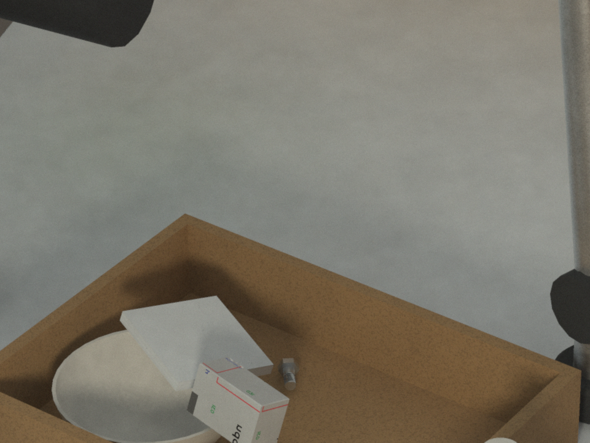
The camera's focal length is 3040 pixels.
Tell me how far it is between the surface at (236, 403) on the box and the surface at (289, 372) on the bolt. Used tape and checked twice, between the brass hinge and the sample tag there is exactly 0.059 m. ~0.17 m.
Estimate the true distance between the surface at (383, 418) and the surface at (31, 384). ~0.29 m.
